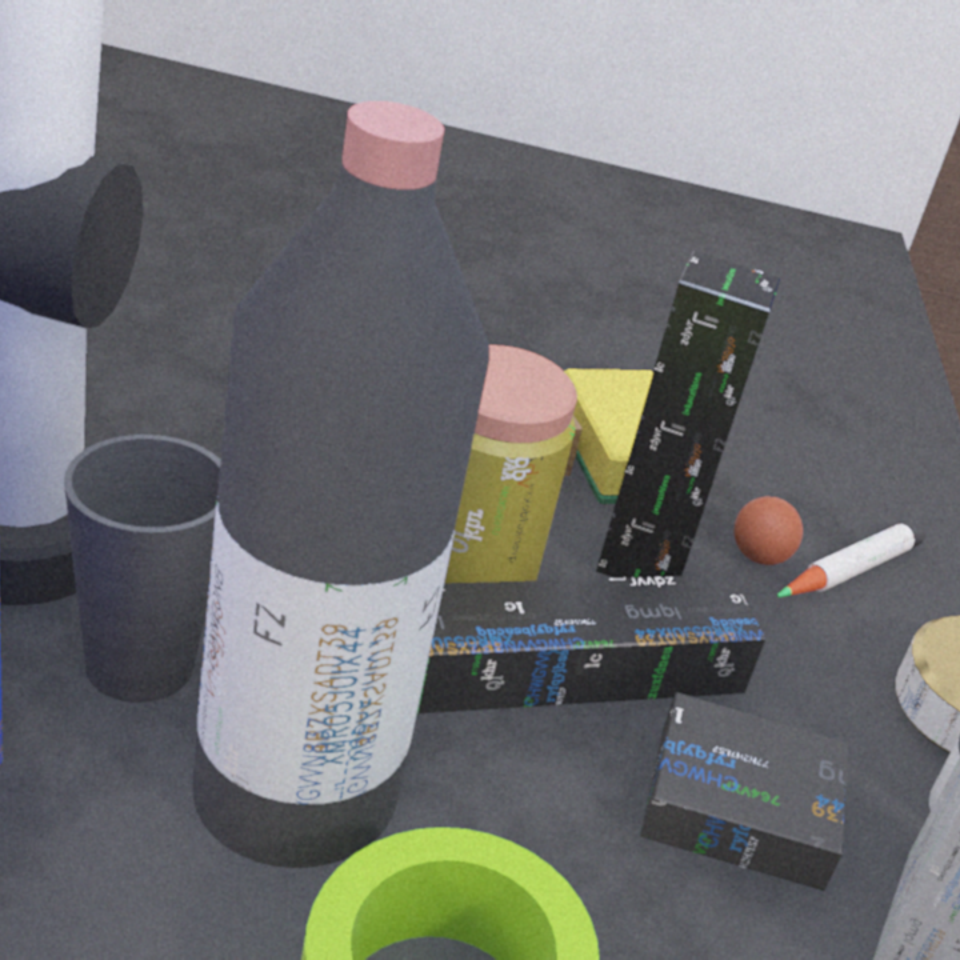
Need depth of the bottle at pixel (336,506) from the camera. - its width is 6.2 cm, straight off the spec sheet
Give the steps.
Actual size ~ 6.2 cm (your figure)
Opposite edges: (220, 474), (461, 495)
Apparent size = sqrt((461 - 220)**2 + (495 - 474)**2) = 242 px
Focal length ~ 1430 px
Distance from the camera = focal length * actual size / apparent size = 1430 * 6.2 / 242 = 36.6 cm
